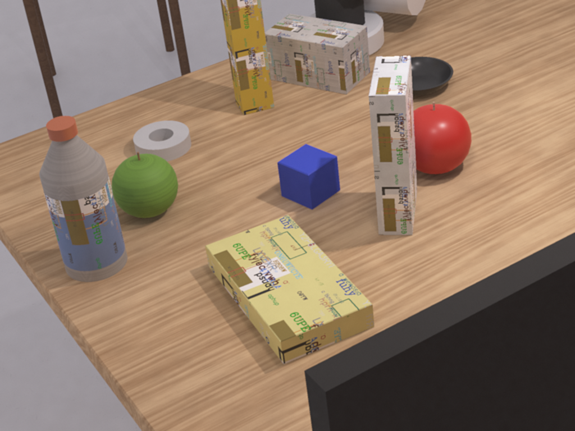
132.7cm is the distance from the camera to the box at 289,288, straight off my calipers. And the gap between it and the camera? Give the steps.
Depth = 132.7 cm, as given
There's nothing to calculate: the depth is 132.7 cm.
